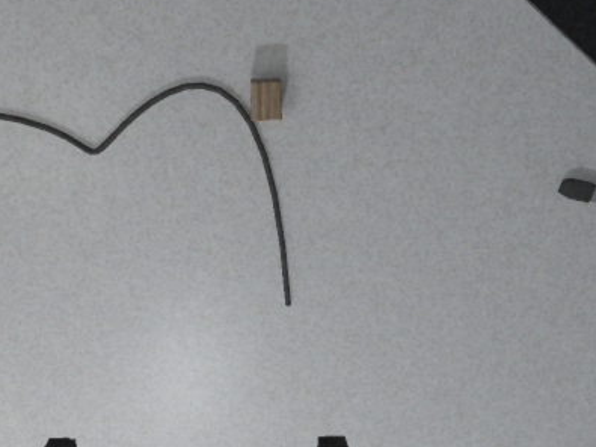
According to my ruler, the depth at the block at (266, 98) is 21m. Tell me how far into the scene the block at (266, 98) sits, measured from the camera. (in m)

About 0.378m, going by the photo. Is 21m a typo?

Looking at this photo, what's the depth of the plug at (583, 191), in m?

0.435m

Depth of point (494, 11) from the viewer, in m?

0.392m

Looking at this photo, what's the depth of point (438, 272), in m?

0.459m

